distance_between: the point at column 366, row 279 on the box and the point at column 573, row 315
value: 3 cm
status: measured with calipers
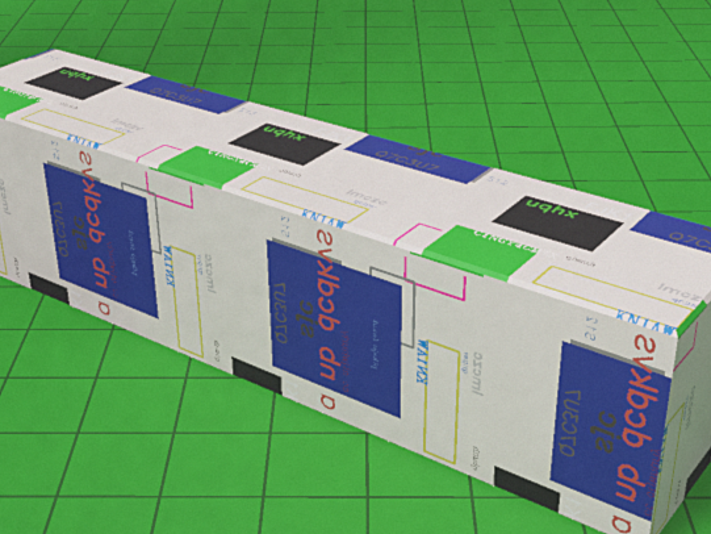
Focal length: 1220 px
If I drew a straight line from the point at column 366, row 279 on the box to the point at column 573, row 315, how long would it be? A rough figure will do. 3 cm
